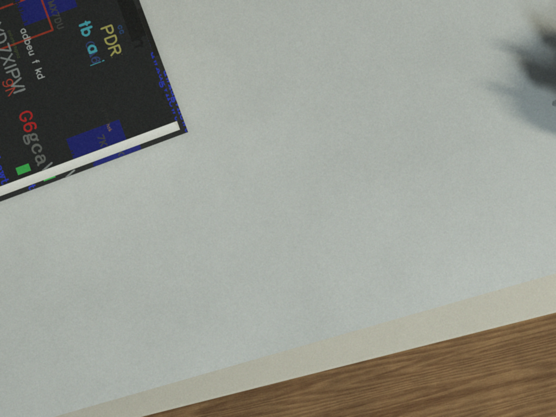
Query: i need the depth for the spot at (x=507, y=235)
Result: 352 mm.
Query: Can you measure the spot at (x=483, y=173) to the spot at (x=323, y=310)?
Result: 64 mm.
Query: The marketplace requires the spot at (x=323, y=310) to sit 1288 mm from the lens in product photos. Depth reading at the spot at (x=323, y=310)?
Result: 352 mm.
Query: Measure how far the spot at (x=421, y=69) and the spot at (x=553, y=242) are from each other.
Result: 66 mm.
